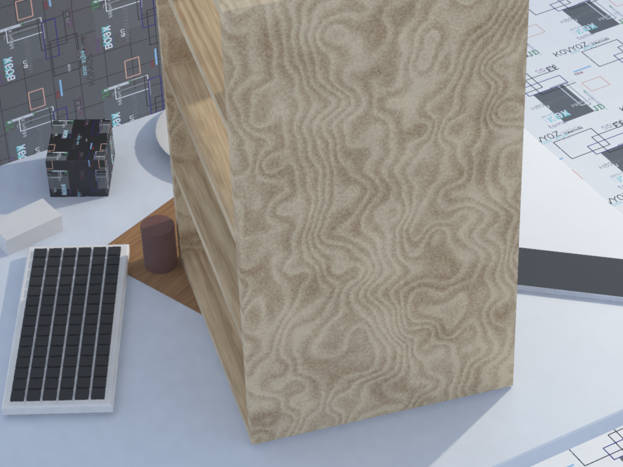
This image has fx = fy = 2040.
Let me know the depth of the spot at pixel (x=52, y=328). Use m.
2.49
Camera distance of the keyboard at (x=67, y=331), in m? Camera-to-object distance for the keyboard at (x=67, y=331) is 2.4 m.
2.4
